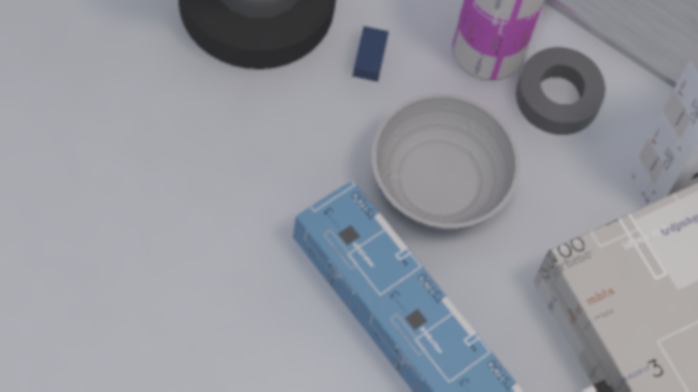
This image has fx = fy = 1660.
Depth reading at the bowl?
1147 mm
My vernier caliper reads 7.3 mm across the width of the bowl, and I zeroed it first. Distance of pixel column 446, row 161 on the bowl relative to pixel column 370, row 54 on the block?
95 mm
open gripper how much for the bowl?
About 100 mm, going by the photo. Is 7.3 mm a typo?
